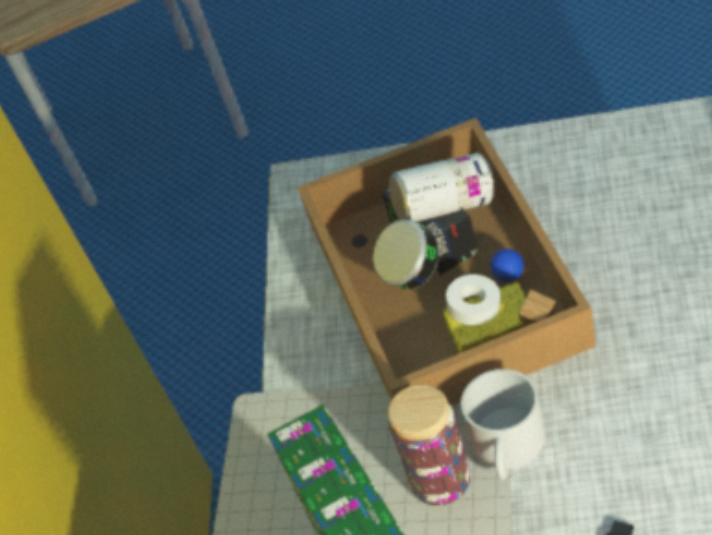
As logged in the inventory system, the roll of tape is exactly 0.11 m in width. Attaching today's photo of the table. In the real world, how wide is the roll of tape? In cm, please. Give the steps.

True span: about 11.0 cm, as given
There's nothing to calculate: the width is 11.0 cm.
